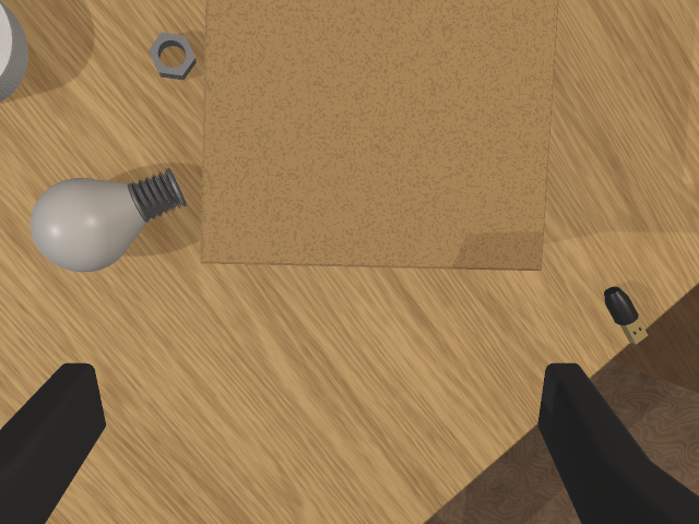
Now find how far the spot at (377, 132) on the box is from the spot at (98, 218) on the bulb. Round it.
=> about 11cm
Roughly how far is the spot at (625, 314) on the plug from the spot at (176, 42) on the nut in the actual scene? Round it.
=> about 24cm
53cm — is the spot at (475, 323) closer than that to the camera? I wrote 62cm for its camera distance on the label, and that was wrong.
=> yes
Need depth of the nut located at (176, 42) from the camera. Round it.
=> about 24cm
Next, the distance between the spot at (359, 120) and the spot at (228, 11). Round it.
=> about 5cm
